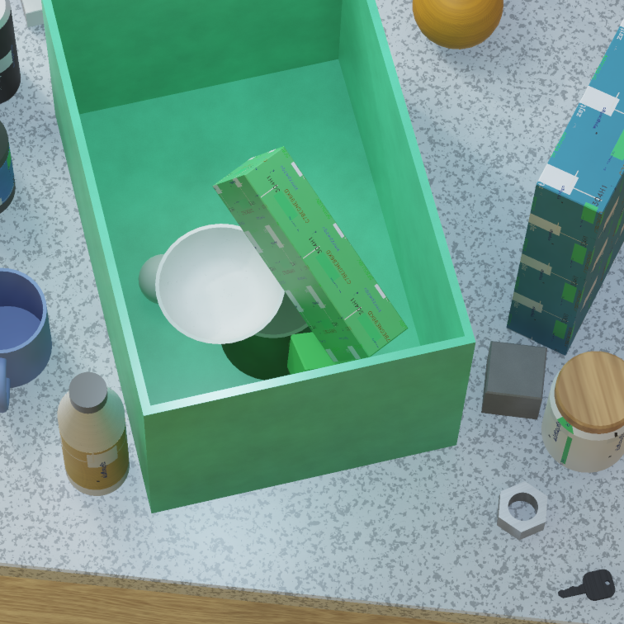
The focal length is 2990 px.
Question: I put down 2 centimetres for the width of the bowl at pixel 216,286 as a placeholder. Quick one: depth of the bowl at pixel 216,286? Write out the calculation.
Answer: True size ≈ 9.5 cm
Opposite edges: (167, 320), (260, 256)
Size in pixels = sqrt((260 - 167)^2 + (320 - 256)^2) = 113 px
Distance = focal length * true size / size in pixels = 2990 * 9.5 / 113 = 251.4 cm
